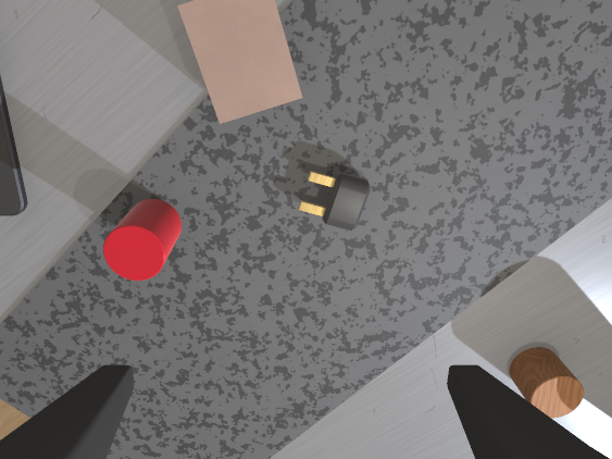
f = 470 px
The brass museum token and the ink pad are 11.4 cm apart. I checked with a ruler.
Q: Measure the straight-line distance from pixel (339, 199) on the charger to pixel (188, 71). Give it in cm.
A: 12.9
